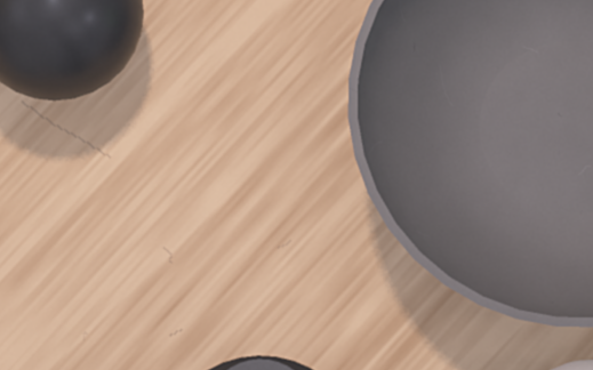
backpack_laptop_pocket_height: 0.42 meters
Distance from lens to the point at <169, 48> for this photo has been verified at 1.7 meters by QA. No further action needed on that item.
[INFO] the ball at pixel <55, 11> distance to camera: 1.64 meters.
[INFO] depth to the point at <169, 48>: 1.7 meters.
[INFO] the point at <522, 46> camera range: 1.7 meters.
